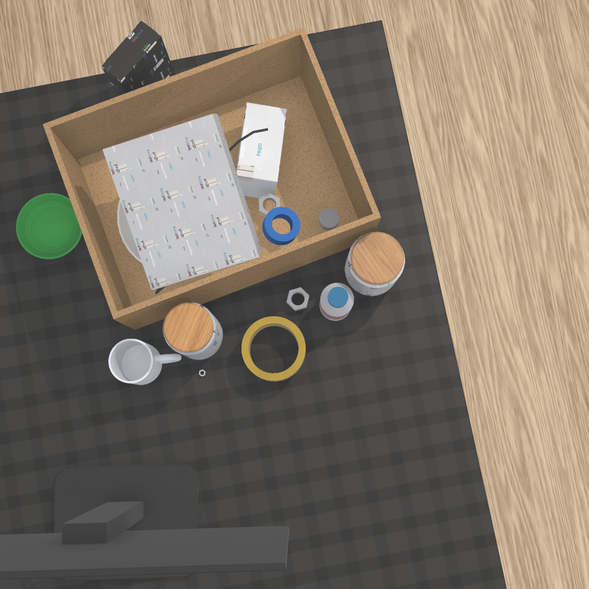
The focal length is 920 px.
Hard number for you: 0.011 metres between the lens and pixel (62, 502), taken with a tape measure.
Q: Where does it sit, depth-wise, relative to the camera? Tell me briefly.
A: I think there's been a mix-up: it looks like 1.41 metres, not 0.011 metres.
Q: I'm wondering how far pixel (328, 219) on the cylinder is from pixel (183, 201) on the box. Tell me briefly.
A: Close to 0.27 metres.
